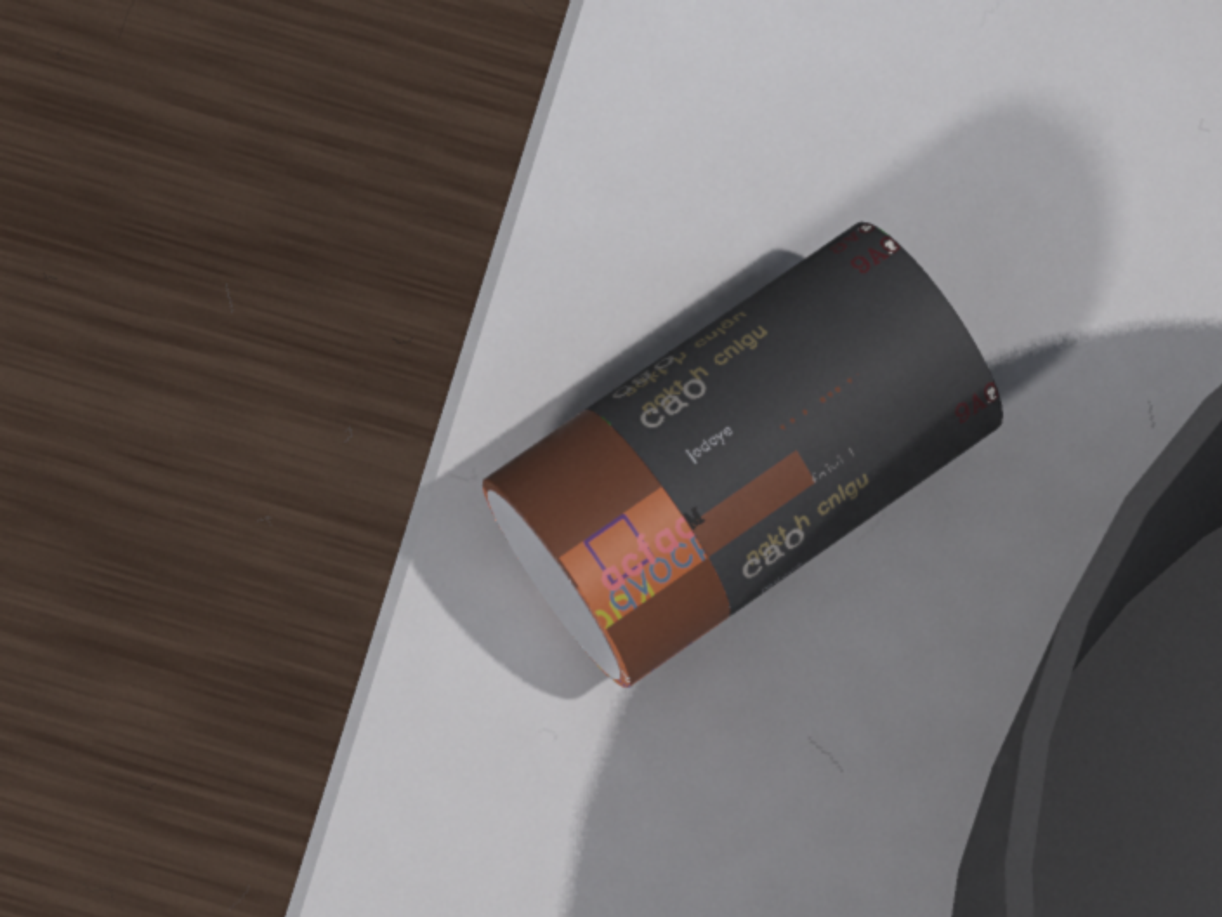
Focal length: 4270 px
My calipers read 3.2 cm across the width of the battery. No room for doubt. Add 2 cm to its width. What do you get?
5.2 cm.
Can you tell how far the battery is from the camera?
Approx. 54.1 cm.
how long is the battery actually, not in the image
Approx. 6.6 cm.
